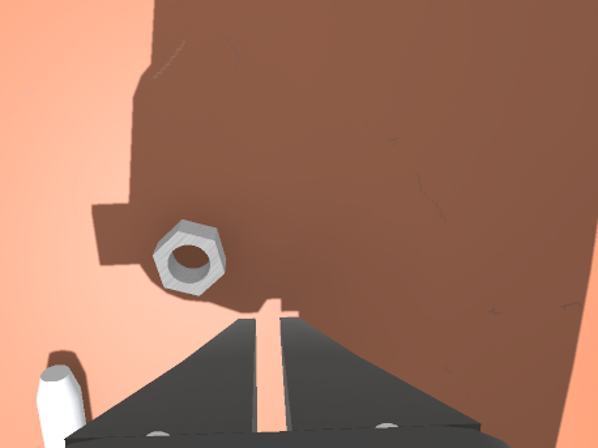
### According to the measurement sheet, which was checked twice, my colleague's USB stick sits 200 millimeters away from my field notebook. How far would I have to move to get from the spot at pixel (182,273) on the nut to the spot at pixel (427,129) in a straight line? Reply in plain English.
Somewhere around 72 millimeters.

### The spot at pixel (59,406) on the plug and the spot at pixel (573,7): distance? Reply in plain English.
Estimated: 162 millimeters.

